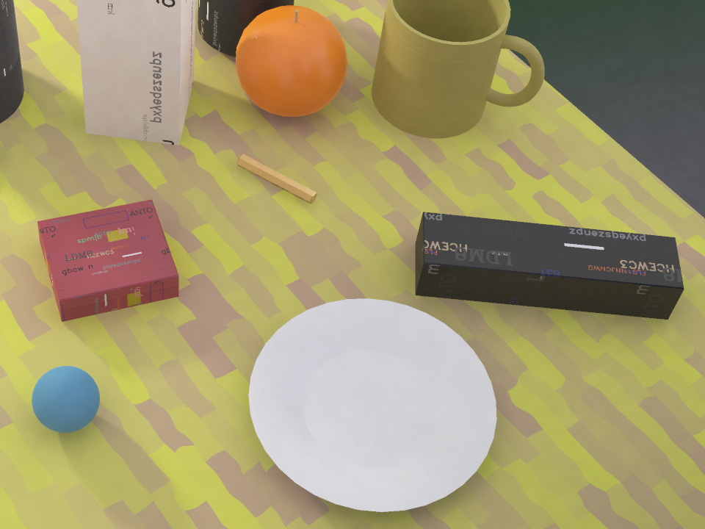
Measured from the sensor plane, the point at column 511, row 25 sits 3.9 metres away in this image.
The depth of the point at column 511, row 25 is 3.9 metres.
